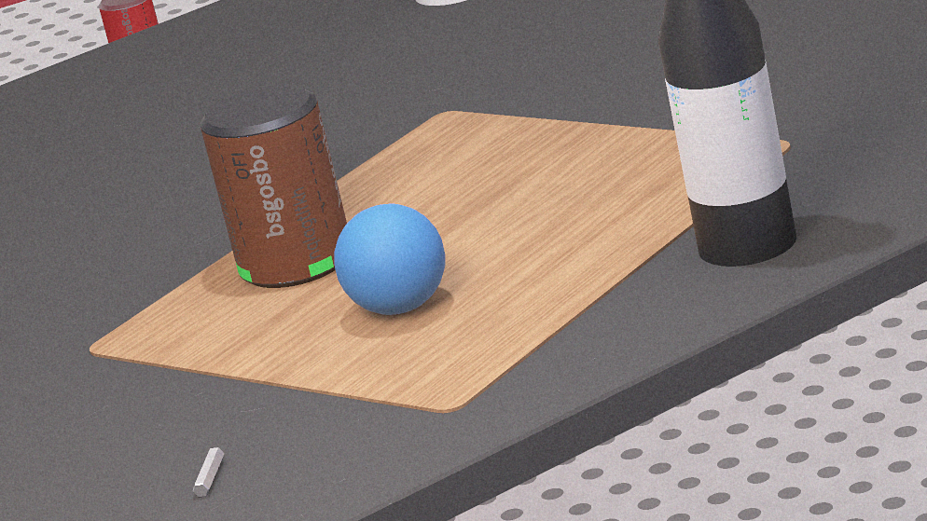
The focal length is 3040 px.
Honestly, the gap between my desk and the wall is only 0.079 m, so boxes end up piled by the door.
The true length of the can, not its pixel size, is 0.13 m.
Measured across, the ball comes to 0.07 m.
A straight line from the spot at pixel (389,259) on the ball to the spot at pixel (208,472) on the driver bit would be 0.19 m long.
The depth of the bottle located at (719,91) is 1.77 m.
